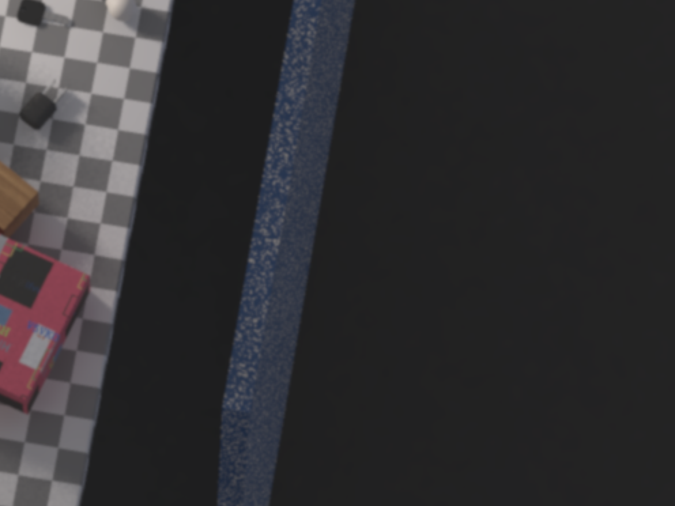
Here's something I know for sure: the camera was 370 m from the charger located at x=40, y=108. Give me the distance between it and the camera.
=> Roughly 370cm. The 370 m figure must have the wrong number or unit.
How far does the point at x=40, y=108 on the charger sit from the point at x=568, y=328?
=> ~96cm.
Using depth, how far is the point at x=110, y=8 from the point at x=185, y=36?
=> ~85cm.
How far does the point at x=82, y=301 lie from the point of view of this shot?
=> ~365cm.
